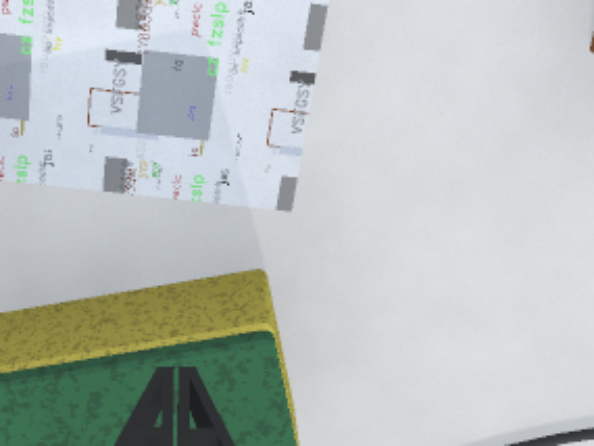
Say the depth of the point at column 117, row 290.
9.7 inches
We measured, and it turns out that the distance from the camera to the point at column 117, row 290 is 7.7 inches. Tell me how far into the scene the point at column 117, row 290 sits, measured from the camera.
7.7 inches
